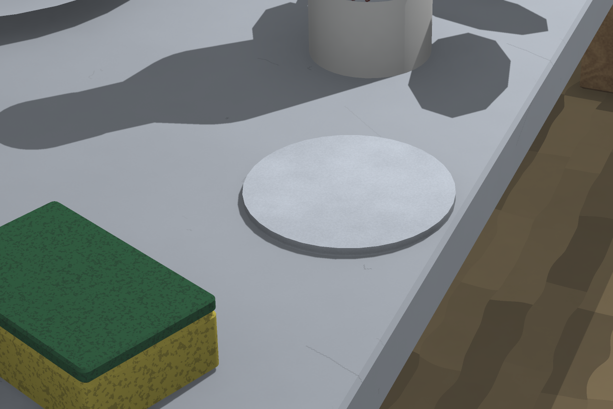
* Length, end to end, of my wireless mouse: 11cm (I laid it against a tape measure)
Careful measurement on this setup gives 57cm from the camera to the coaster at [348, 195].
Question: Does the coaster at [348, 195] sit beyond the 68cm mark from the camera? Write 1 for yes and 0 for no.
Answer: 0

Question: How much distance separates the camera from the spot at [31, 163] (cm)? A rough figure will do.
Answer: 60cm.

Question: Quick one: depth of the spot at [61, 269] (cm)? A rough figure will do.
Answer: The camera is 50cm from the spot at [61, 269].

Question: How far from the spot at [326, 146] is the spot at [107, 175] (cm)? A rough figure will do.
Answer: It comes to 7cm.

